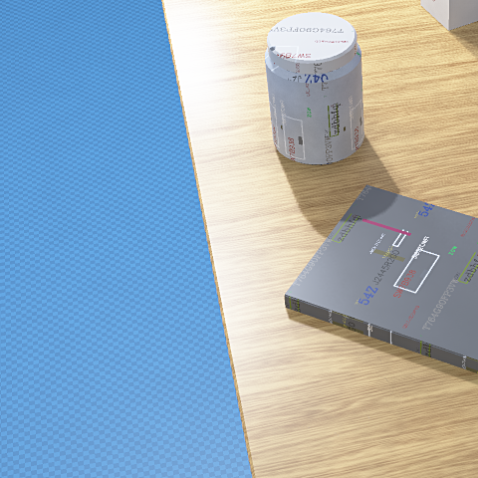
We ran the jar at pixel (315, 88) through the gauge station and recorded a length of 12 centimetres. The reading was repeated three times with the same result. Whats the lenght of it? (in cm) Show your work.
Physical span = 12.0 cm (as stated)
No estimate is needed, so the answer is 12.0 cm.
